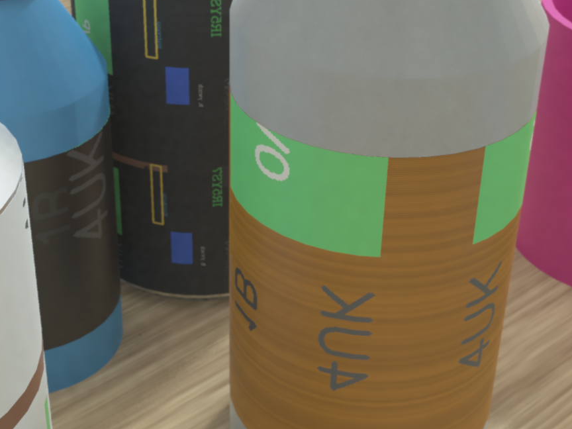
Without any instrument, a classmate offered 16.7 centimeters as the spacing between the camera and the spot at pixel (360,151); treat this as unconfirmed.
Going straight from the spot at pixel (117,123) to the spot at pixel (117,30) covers 2.9 centimeters.
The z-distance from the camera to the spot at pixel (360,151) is 22.4 centimeters.
